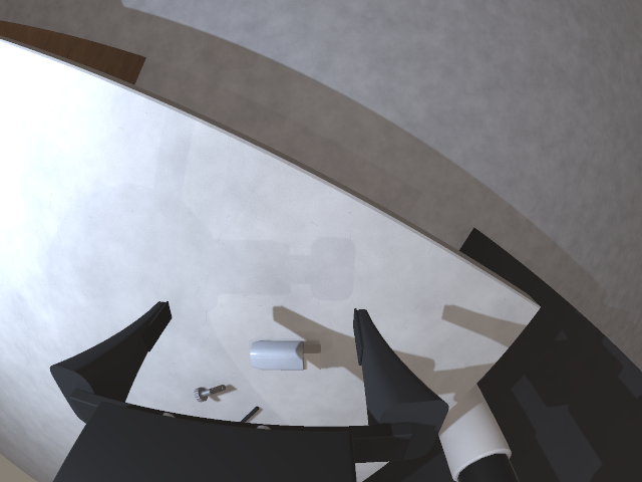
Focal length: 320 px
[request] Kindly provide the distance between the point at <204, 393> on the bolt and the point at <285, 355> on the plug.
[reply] About 10.4cm.
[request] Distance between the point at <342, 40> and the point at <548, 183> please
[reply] About 80cm.
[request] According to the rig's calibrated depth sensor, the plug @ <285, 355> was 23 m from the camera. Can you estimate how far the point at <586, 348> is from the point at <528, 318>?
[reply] About 33.6cm.
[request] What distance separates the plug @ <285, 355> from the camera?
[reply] It looks closer to 23.2cm, so I'd double-check that 23 m.
